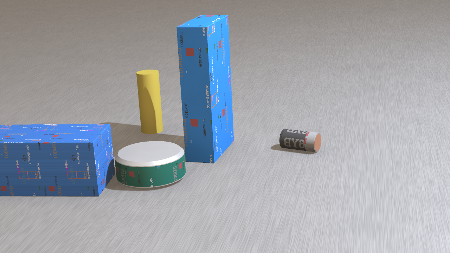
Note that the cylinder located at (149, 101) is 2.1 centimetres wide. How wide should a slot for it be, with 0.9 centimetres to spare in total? Going by the figure you gave, it's 3 centimetres.
